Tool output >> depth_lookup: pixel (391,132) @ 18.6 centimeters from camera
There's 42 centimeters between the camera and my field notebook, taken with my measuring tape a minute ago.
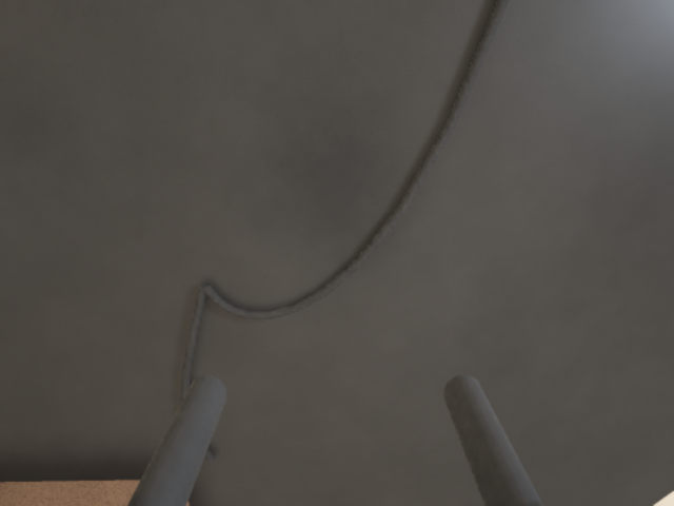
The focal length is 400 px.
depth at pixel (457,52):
17.5 centimeters
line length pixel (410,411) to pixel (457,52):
19.6 centimeters
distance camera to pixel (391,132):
18.6 centimeters
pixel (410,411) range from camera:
24.2 centimeters
